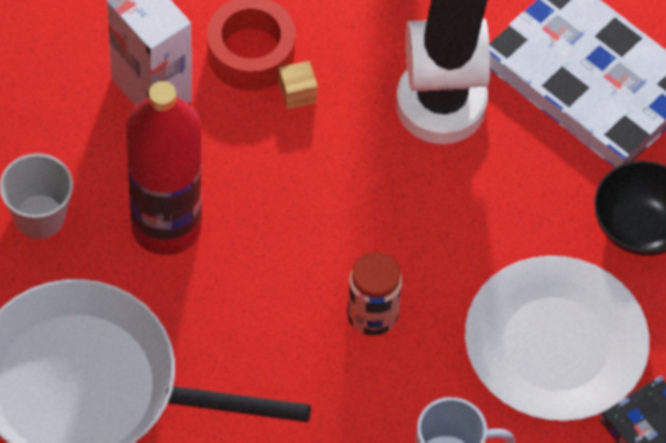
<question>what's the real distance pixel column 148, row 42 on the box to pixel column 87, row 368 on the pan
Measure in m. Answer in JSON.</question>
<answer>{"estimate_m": 0.4}</answer>
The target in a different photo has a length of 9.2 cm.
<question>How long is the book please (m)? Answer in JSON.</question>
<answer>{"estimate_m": 0.24}</answer>
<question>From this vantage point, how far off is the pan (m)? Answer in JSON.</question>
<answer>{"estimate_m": 3.61}</answer>
